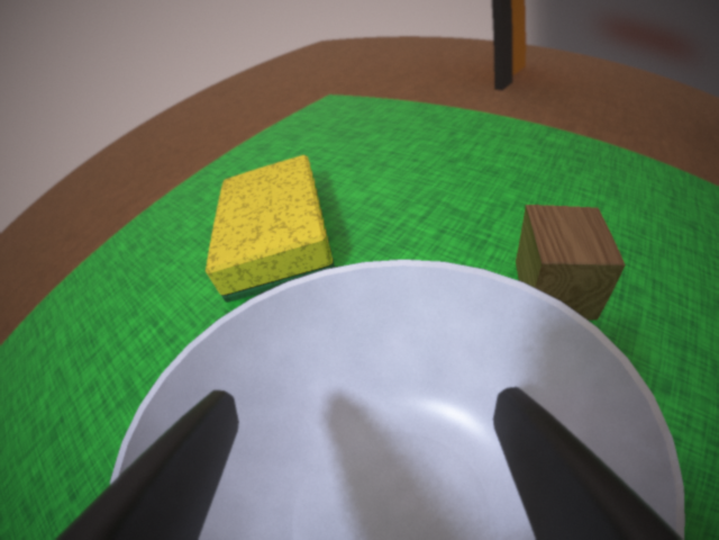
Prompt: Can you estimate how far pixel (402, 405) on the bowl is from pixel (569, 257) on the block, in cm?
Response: 9.2

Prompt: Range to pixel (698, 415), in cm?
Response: 9.7

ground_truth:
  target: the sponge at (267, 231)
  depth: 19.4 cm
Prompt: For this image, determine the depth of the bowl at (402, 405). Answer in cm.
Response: 13.4

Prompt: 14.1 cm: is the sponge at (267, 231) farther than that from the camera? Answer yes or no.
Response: yes

